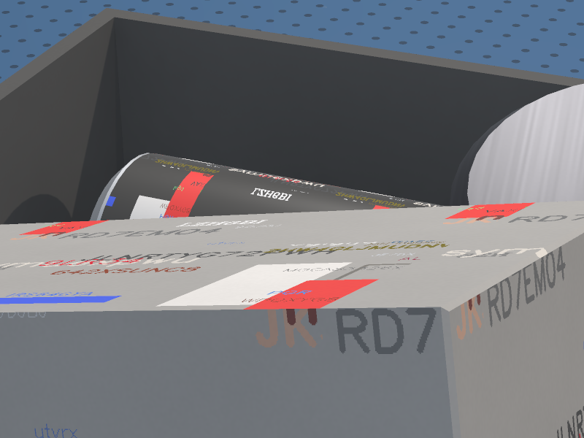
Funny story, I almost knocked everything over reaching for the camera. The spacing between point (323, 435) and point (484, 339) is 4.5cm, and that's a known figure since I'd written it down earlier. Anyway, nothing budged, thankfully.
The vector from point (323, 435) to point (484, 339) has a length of 4.5cm.
